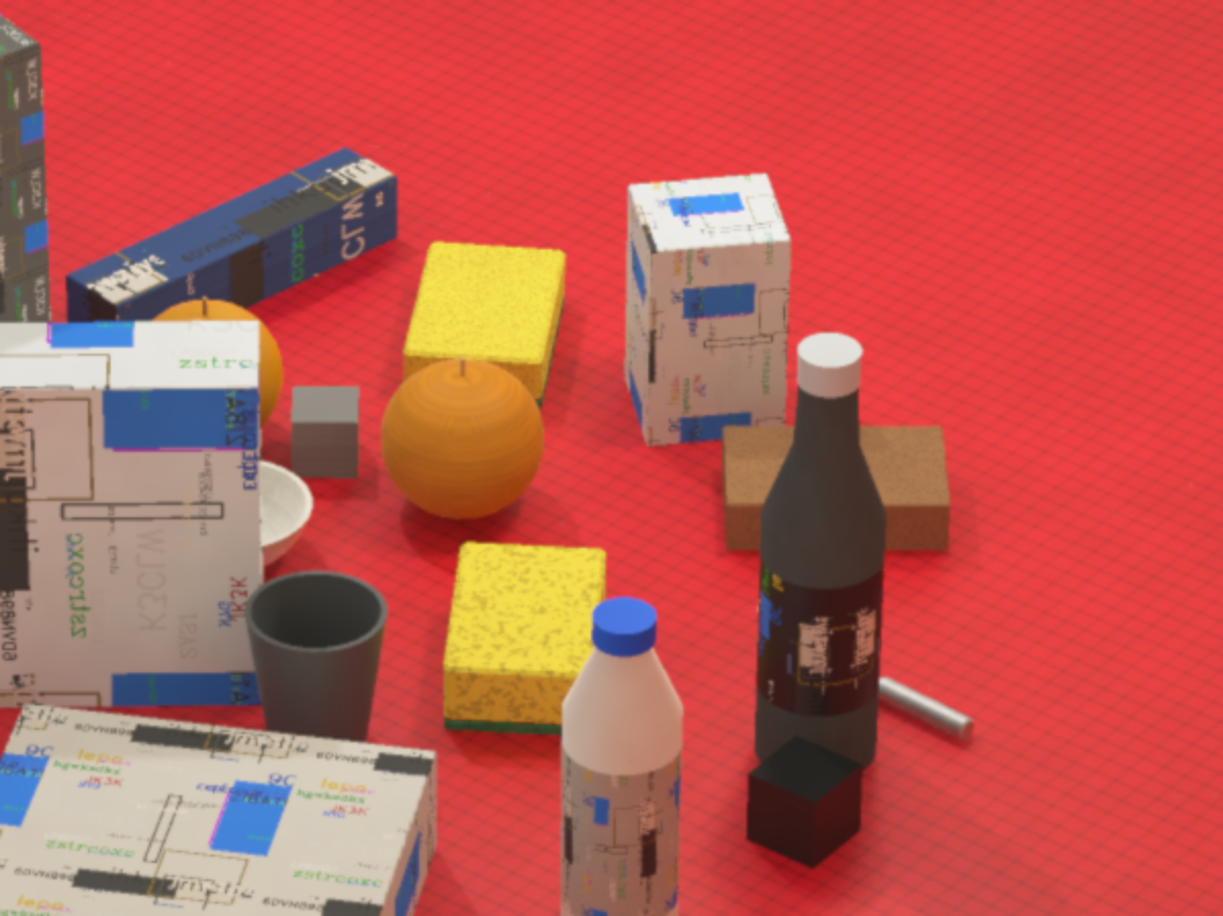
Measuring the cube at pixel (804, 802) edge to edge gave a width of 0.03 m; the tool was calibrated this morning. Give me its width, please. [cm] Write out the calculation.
Real size ~ 3.0 cm (your figure)
Answer: 3.0 cm
